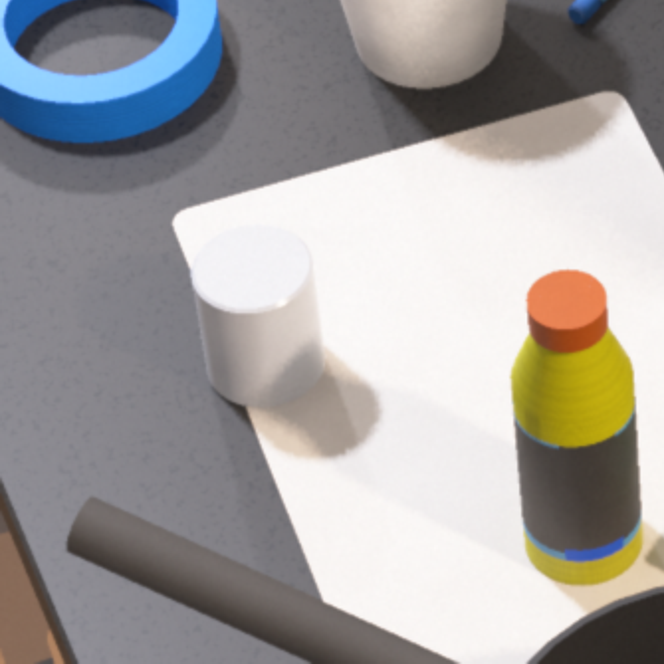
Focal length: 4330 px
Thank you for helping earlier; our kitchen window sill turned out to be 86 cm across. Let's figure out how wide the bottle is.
The physical width of the bottle comes out to 5 cm.
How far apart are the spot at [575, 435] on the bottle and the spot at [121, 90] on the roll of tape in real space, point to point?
From the spot at [575, 435] on the bottle to the spot at [121, 90] on the roll of tape it is 33 cm.
